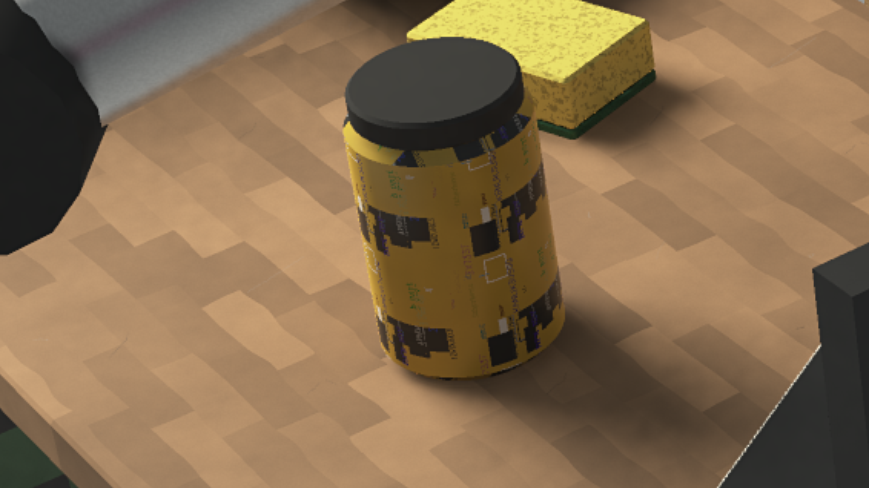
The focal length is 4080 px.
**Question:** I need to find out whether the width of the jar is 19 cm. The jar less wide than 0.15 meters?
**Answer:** yes

